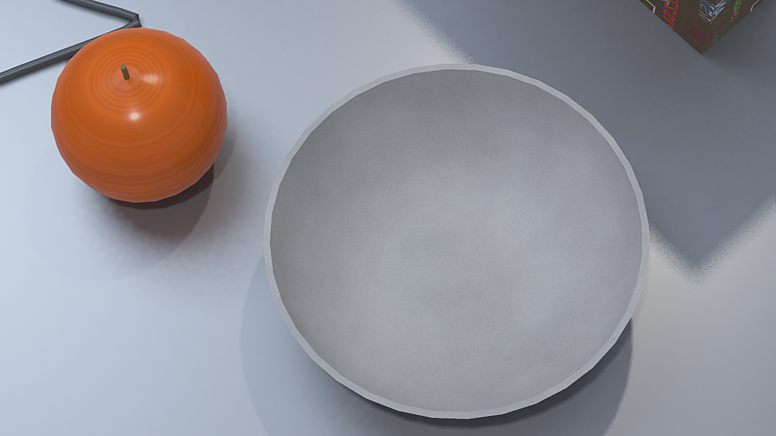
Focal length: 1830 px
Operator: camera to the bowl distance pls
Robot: approximately 0.849 m
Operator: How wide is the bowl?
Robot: approximately 0.169 m
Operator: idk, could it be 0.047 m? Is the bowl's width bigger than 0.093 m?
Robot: yes
